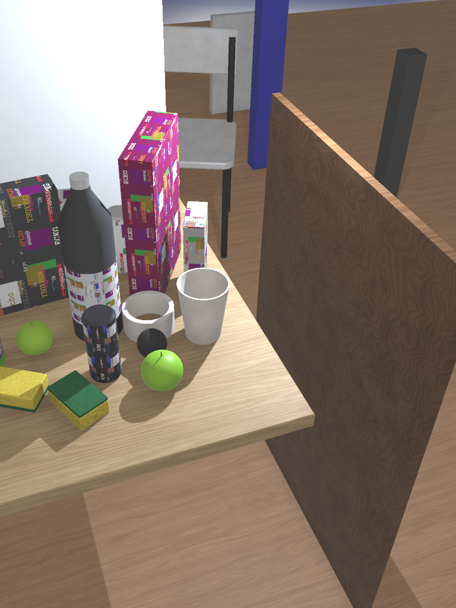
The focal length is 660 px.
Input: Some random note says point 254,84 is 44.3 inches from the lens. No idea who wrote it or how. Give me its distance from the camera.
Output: 128.9 inches
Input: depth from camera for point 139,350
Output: 44.7 inches
